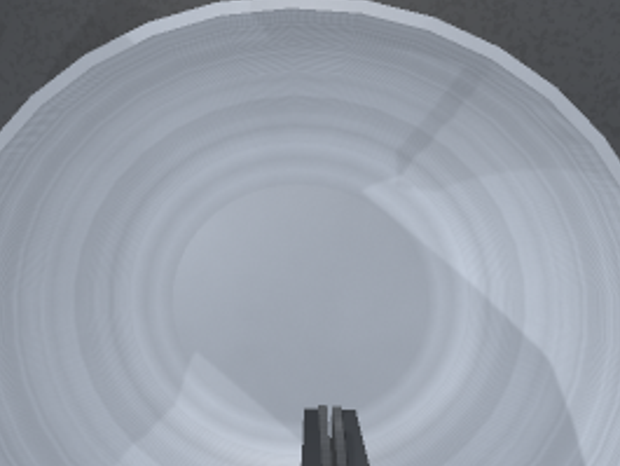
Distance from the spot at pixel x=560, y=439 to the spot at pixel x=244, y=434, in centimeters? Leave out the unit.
9.4
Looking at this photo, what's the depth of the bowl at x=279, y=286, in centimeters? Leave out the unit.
22.7
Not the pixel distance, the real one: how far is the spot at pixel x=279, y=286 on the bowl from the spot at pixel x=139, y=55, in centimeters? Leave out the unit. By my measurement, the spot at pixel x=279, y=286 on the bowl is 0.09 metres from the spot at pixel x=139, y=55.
9
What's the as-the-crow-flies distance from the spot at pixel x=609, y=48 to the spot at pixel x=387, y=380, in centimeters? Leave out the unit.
12.3
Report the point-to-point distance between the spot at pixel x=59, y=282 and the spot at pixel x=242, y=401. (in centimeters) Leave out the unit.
7.1
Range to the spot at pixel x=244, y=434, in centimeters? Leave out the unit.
25.8
